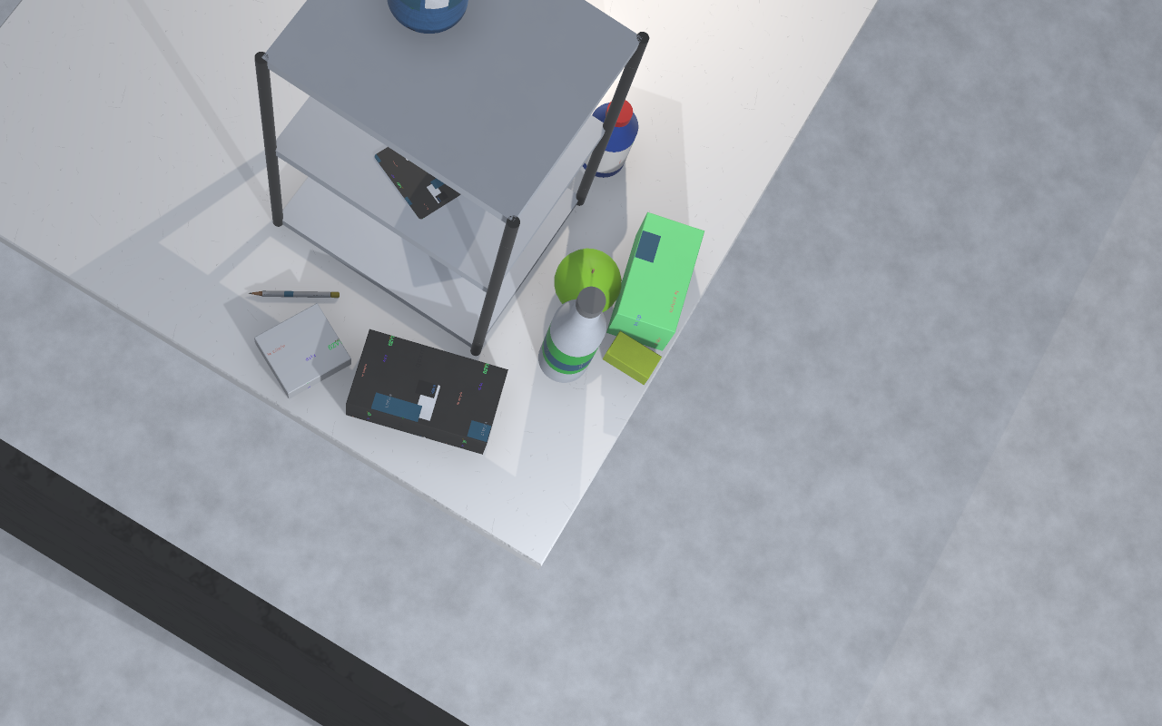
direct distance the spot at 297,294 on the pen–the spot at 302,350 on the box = 0.08 m
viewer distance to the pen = 1.93 m
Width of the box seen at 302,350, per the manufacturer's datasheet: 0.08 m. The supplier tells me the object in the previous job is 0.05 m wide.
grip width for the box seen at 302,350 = 0.08 m
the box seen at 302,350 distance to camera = 1.83 m
